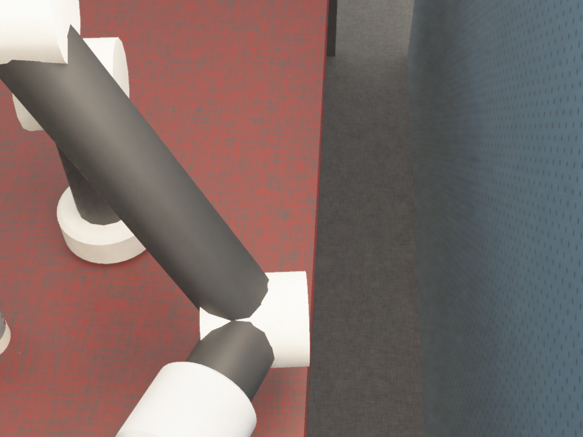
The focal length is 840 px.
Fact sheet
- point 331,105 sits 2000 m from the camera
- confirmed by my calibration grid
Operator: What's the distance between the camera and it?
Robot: About 1951 millimetres, going by the photo. Is 2000 m a typo?
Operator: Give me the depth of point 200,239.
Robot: Approximately 526 millimetres.
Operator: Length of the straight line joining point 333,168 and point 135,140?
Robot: Approximately 1345 millimetres.
